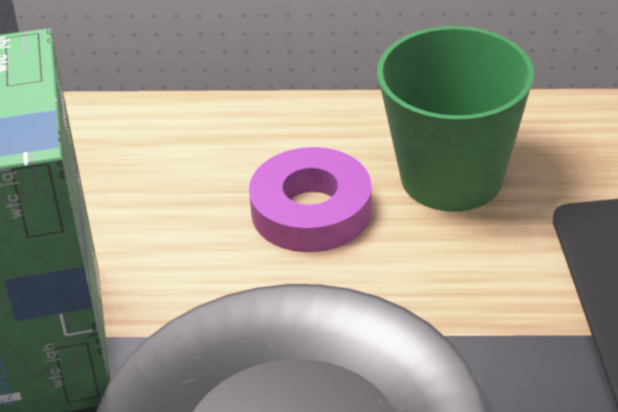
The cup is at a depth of 31.9 inches.
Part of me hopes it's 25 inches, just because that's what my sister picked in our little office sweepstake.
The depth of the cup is 31.9 inches.
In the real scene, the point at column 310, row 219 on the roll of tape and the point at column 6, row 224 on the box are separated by 8.1 inches, point to point.
